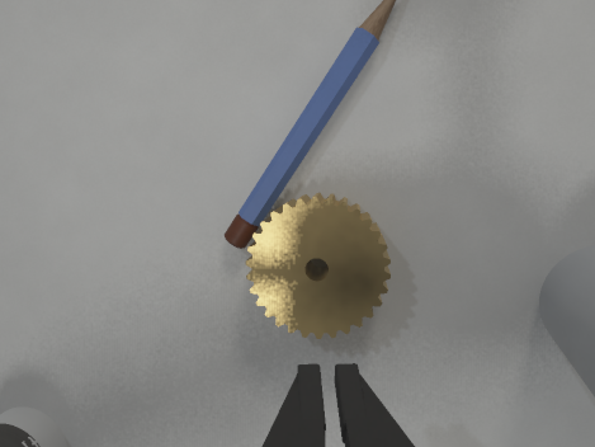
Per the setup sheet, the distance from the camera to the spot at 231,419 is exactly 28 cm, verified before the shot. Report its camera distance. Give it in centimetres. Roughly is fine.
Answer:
28 cm
